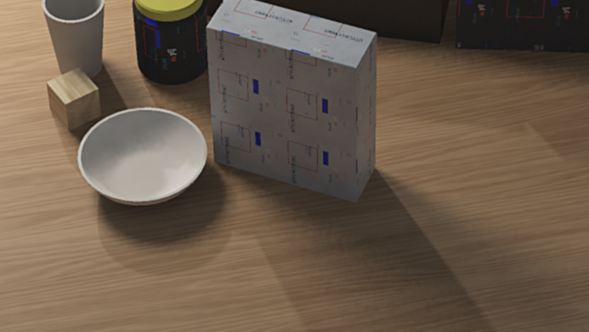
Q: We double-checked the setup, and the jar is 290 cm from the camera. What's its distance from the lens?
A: 290 cm
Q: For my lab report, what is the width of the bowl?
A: around 17 cm
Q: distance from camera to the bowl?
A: around 288 cm
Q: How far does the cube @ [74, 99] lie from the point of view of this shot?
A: around 290 cm
